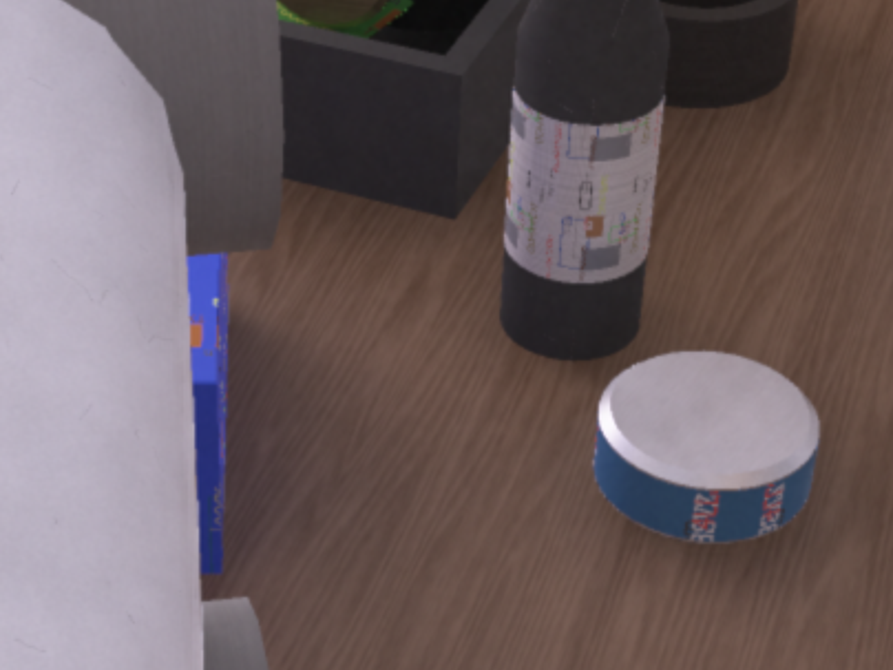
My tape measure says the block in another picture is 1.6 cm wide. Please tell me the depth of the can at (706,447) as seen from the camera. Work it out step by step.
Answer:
True size ≈ 8.2 cm
Edge pixels: (598, 436), (813, 458)
Size in pixels = √((813 - 598)² + (458 - 436)²) = 216 px
Focal length ≈ 2470 px
Distance = focal length · true size / size in pixels = 2470 · 8.2 / 216 = 93.8 cm
